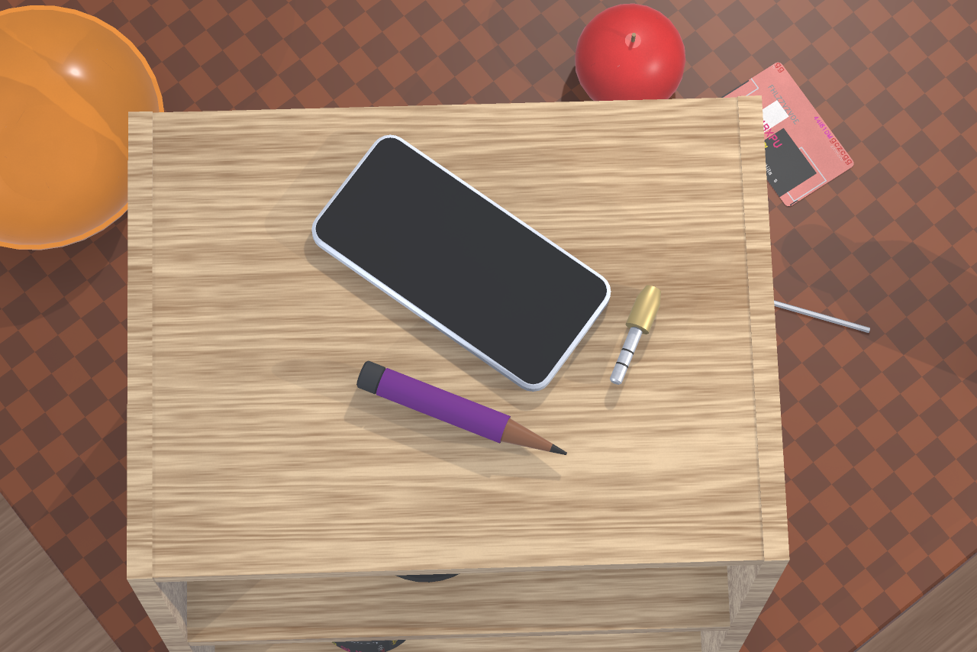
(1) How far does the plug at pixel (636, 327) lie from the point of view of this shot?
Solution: 144 cm.
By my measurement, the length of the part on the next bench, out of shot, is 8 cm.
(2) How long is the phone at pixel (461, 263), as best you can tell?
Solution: 14 cm.
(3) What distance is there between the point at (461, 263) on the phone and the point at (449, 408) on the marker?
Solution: 8 cm.
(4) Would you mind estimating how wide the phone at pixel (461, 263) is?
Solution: 7 cm.
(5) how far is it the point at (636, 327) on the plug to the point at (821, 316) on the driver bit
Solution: 43 cm.
